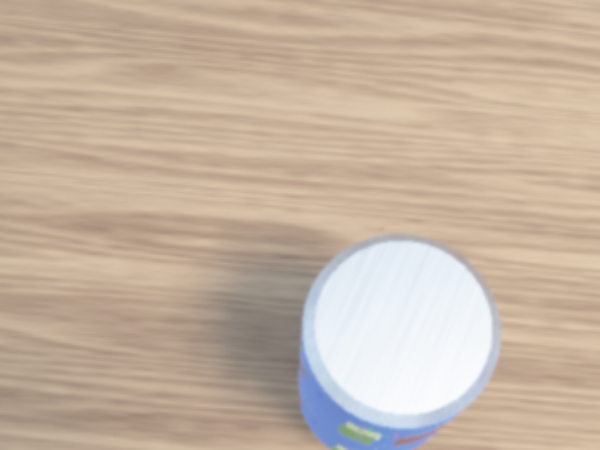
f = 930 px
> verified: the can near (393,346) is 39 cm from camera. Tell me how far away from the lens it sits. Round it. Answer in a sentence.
The depth is 39 cm.
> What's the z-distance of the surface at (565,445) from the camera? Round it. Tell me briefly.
53 cm.
